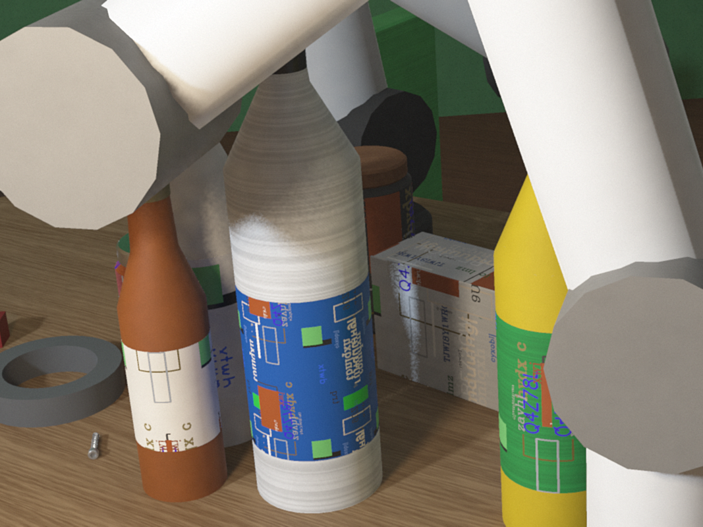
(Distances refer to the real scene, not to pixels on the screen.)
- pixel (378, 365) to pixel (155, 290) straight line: 27 cm
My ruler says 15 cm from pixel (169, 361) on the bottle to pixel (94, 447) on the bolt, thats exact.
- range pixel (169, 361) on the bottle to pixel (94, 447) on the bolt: 15 cm
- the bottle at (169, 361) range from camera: 95 cm
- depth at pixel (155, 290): 94 cm
